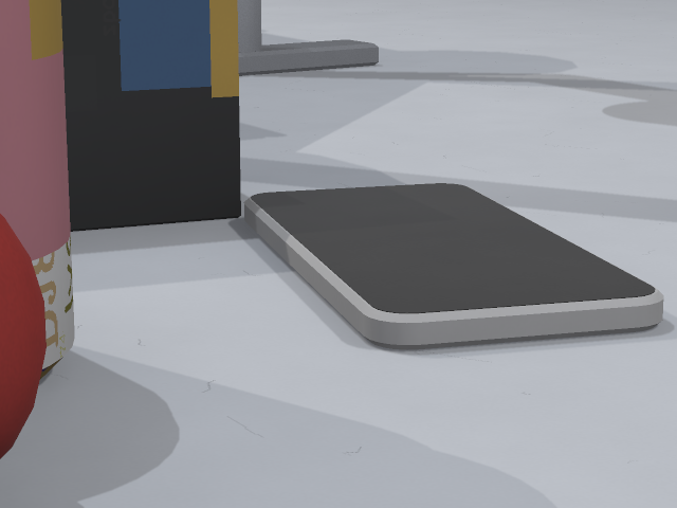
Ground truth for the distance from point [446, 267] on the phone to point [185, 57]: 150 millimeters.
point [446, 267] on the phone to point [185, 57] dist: 150 millimeters
